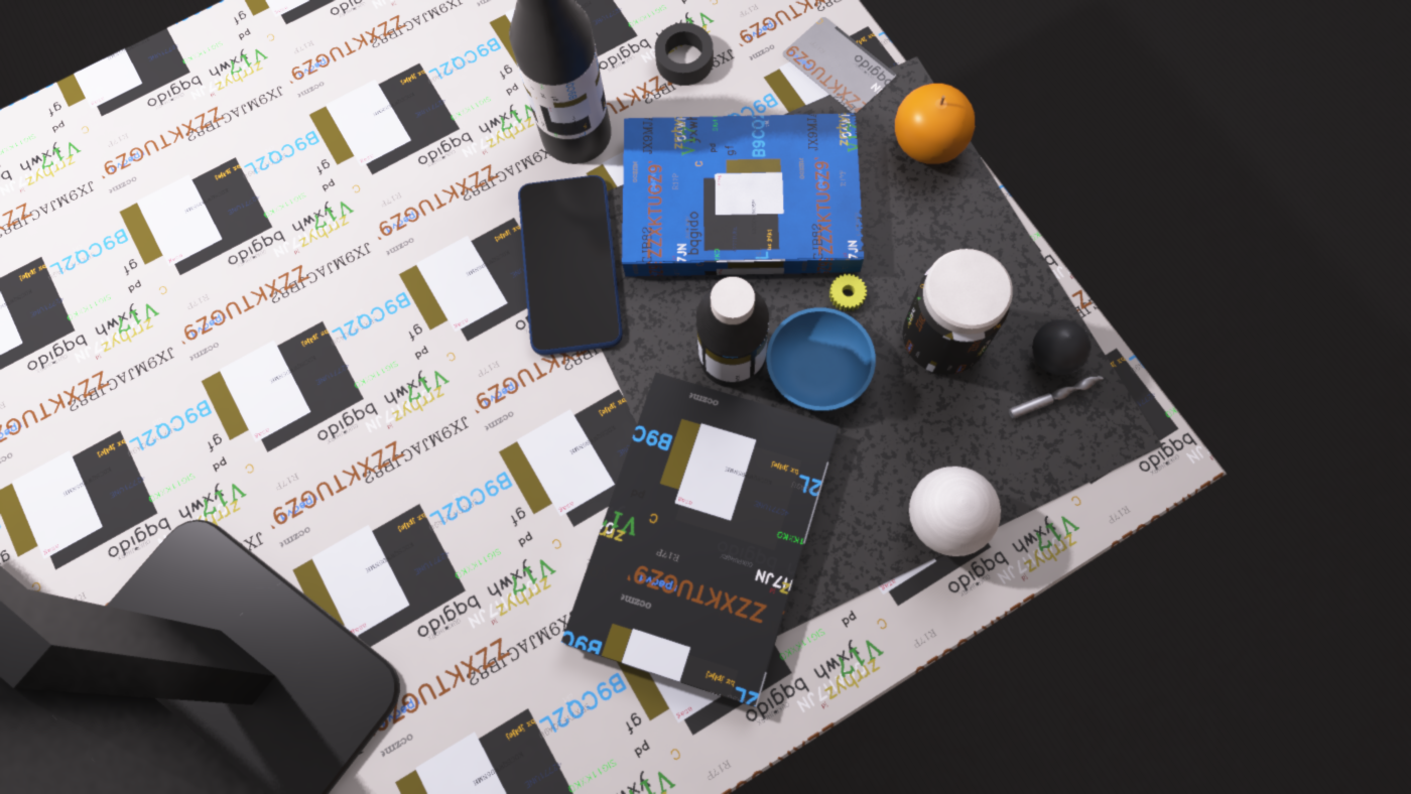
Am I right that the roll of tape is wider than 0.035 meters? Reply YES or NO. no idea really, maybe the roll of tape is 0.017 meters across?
YES.
